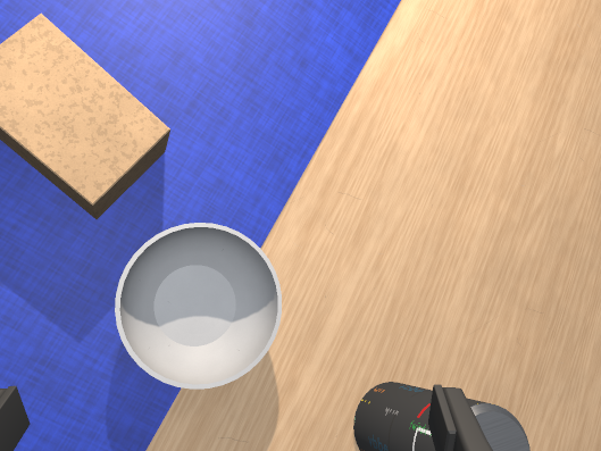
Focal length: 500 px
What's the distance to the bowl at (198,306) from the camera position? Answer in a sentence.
The z-distance from the camera to the bowl at (198,306) is 363 millimetres.
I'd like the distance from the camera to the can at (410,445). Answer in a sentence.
The scene depth at the can at (410,445) is 310 millimetres.
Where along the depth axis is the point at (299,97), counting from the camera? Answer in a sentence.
Measured from the camera, the point at (299,97) is 425 millimetres away.
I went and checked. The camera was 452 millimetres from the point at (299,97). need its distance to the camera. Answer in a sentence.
The distance between the lens and the point at (299,97) is 452 millimetres.
